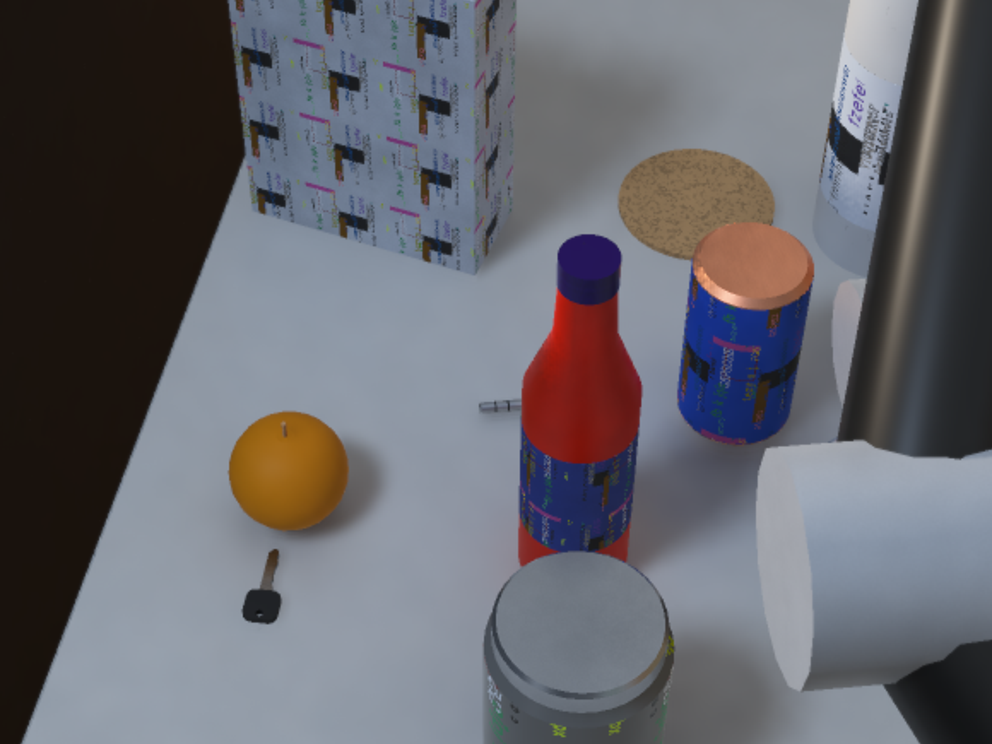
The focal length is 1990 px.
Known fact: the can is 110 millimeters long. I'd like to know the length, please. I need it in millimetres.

110 millimeters.

